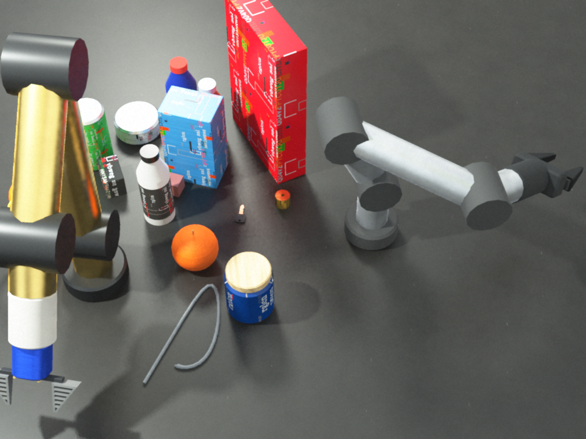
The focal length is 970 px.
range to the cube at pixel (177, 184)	1.7 m
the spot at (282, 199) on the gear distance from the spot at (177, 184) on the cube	0.2 m
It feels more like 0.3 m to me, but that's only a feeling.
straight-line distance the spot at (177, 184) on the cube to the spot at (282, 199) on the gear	0.2 m
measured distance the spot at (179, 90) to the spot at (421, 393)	0.6 m
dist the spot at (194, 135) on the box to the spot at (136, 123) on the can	0.2 m
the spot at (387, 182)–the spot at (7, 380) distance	0.6 m
